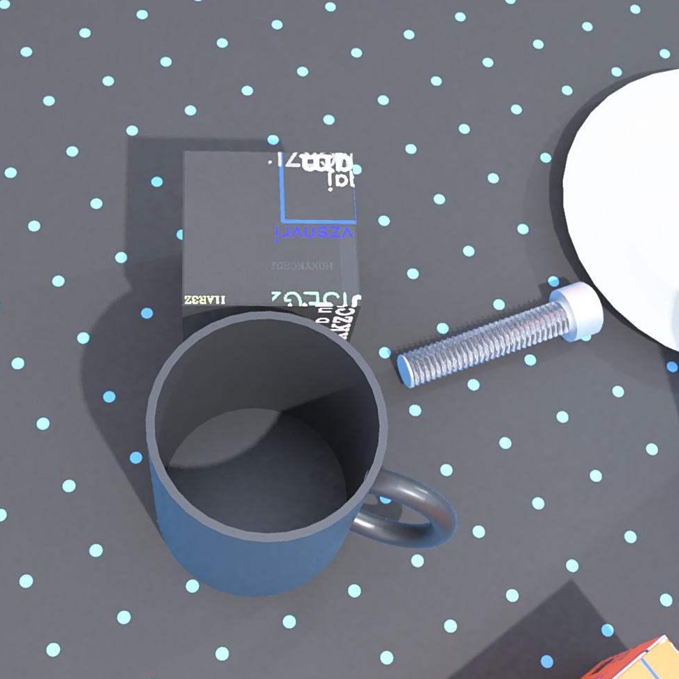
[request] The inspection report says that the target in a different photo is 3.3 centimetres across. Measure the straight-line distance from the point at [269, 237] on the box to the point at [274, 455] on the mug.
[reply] 10.6 centimetres
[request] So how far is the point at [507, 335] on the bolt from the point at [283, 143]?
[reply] 14.6 centimetres
